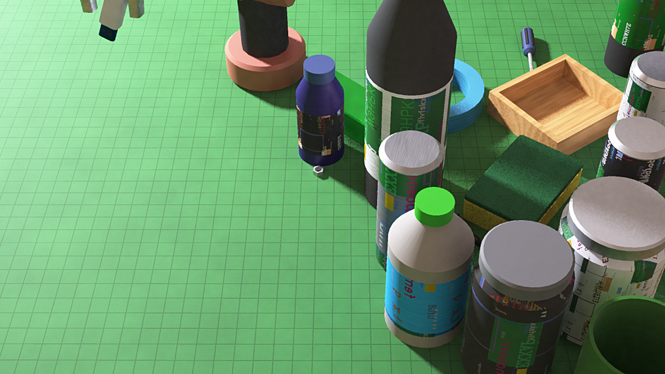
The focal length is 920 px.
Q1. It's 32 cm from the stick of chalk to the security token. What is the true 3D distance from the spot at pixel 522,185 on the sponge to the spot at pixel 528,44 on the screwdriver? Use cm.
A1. Approximately 24.9 cm

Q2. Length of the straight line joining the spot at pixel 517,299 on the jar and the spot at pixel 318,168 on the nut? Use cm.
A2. Approximately 32.2 cm

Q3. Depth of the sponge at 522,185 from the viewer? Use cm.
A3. Approximately 86.3 cm

